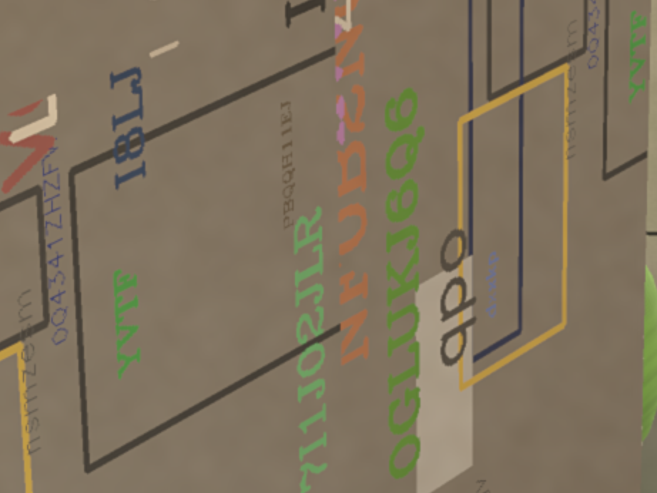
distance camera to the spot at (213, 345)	0.394 meters
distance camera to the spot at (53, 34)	0.357 meters
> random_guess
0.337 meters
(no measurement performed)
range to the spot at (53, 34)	0.357 meters
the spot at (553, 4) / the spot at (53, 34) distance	0.103 meters
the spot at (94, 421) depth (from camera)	0.378 meters
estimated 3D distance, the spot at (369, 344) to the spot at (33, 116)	0.079 meters
